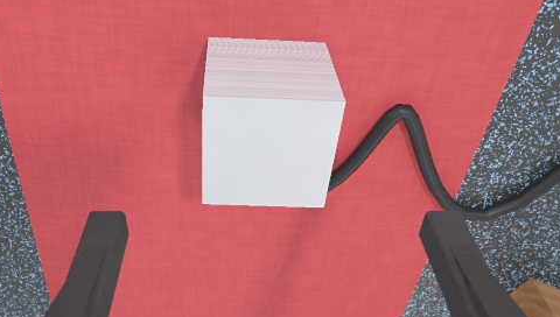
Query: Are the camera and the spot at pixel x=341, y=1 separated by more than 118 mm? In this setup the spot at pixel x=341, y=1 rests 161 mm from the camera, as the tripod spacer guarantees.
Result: Yes
